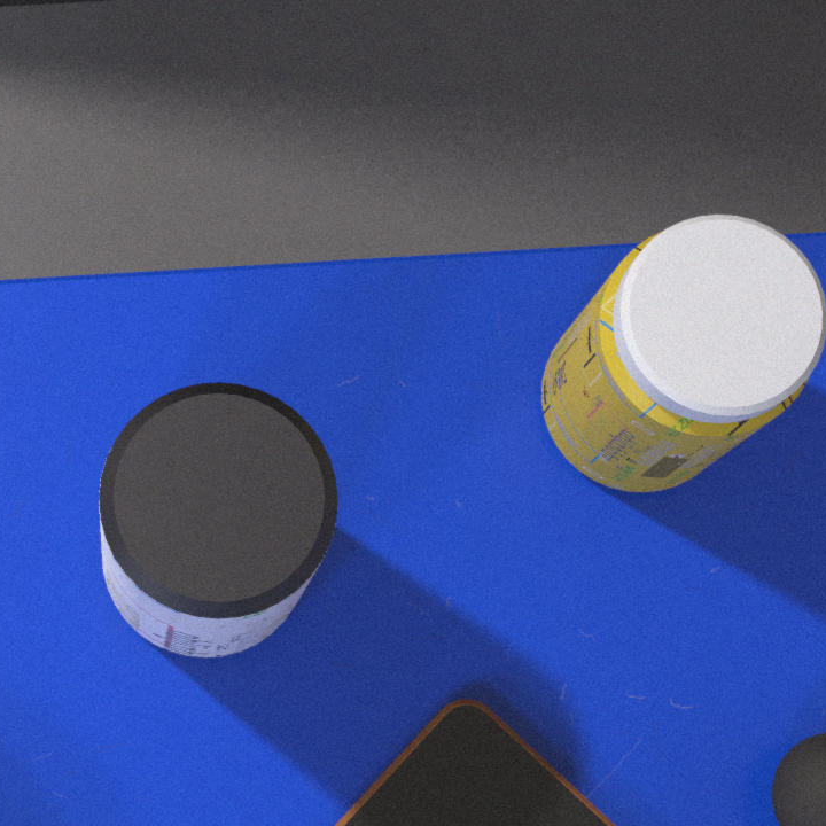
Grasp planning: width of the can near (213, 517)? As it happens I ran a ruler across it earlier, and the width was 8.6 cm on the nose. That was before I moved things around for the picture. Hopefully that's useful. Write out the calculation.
True span = 8.6 cm (given)
So the width is 8.6 cm.
